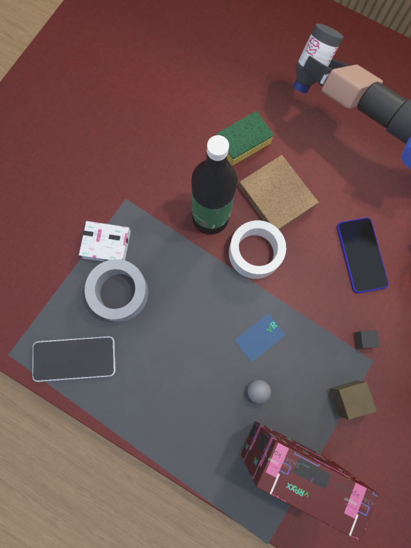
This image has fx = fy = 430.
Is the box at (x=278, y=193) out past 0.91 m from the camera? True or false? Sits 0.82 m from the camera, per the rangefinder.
False
